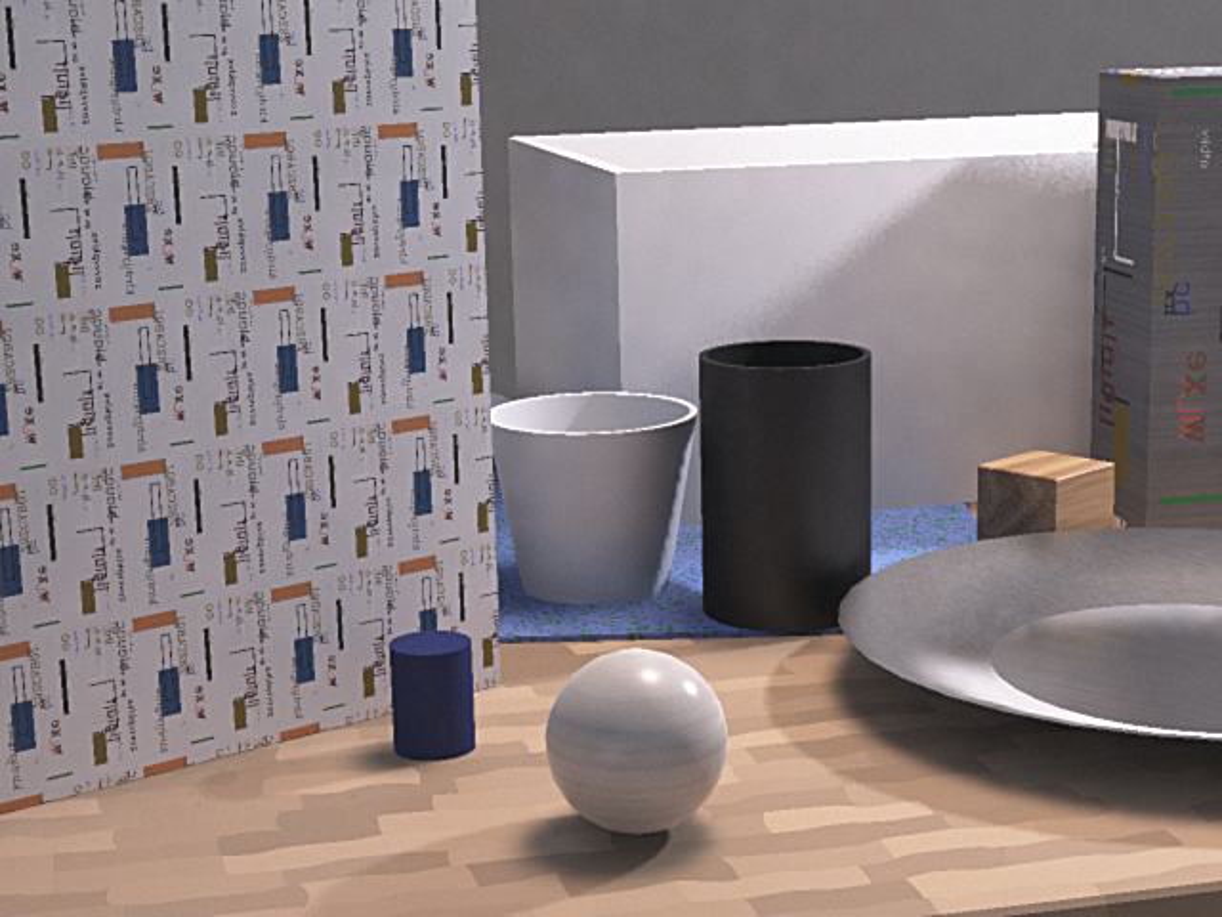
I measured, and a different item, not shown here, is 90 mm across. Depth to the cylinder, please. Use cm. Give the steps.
Physical size ≈ 2.7 cm
Edge pixels: (393, 697), (473, 694)
Size in the image = √((473 - 393)² + (697 - 694)²) = 80 px
Focal length ≈ 2170 px
Depth = focal length · physical size / size in the image = 2170 · 2.7 / 80 = 73.2 cm
